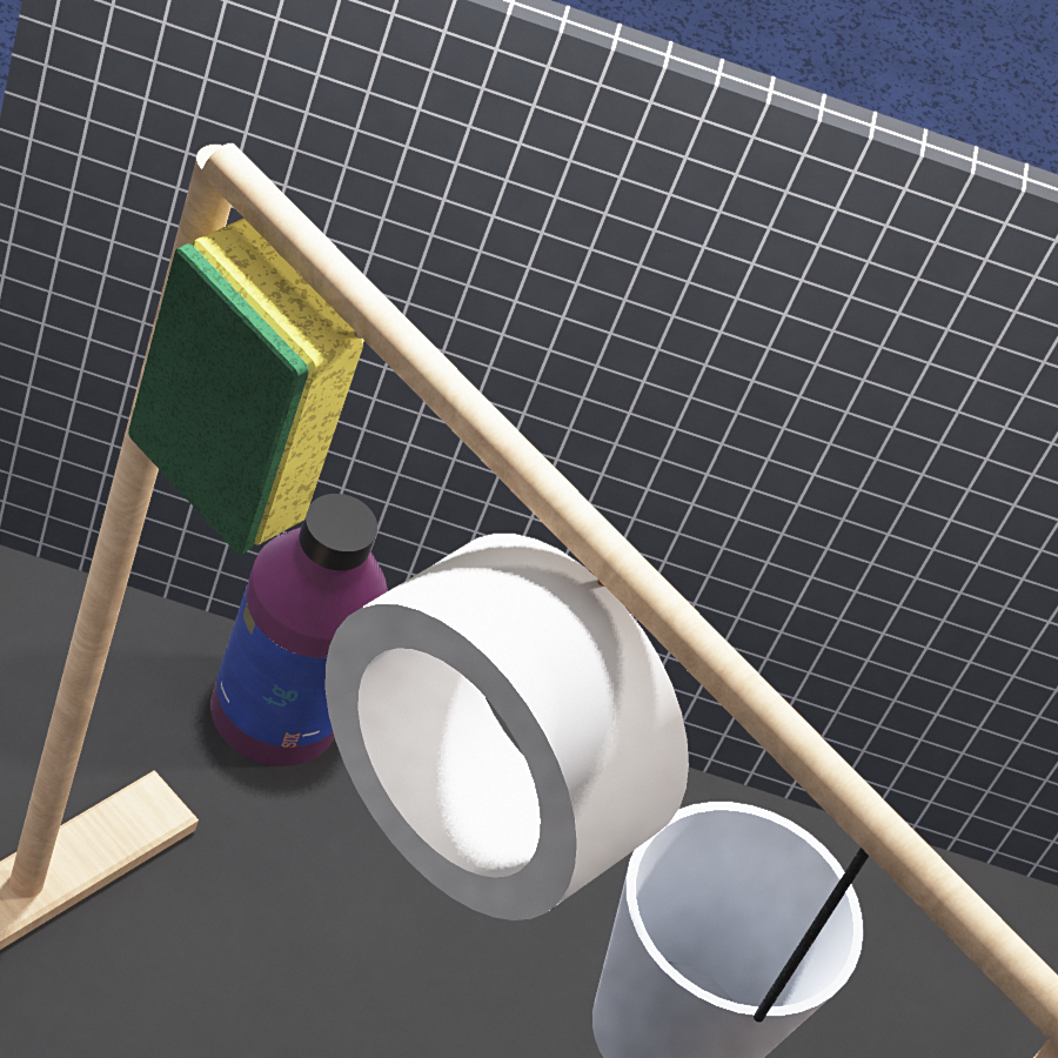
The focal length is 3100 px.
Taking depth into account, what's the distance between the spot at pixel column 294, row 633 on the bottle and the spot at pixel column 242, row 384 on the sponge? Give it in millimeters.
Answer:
346 mm
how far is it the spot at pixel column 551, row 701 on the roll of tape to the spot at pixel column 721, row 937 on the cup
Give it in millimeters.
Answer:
179 mm
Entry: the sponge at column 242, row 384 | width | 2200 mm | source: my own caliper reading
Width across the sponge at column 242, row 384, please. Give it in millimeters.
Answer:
That 2200 mm doesn't fit this picture. I'd estimate 65 mm.
